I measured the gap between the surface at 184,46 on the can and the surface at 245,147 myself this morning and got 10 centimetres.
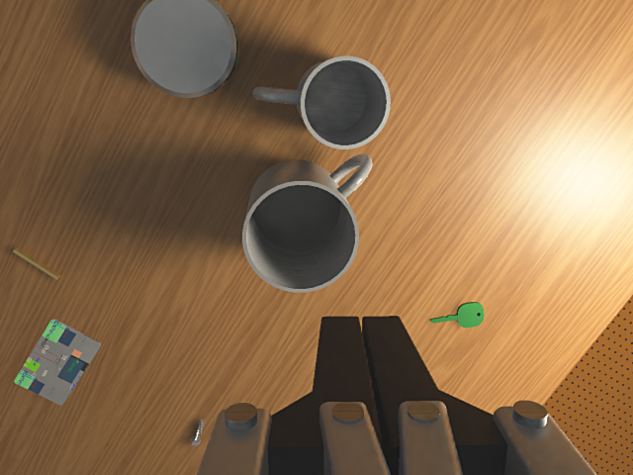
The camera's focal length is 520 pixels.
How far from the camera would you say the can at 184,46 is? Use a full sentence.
The camera is separated from the can at 184,46 by 41 centimetres.
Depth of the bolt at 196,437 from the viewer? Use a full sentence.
The camera is separated from the bolt at 196,437 by 55 centimetres.
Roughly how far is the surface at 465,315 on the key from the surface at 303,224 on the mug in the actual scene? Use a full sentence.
As the crow flies, the surface at 465,315 on the key to the surface at 303,224 on the mug is 19 centimetres.
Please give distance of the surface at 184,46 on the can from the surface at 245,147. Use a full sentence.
Going straight from the surface at 184,46 on the can to the surface at 245,147 covers 10 centimetres.
